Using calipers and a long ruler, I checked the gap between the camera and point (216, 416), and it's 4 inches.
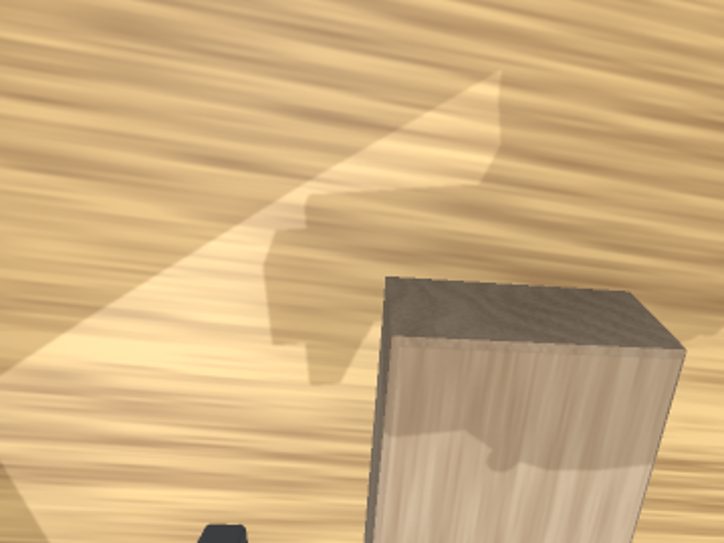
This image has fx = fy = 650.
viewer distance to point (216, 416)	4 inches
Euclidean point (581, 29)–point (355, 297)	2 inches
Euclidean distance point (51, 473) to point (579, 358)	3 inches
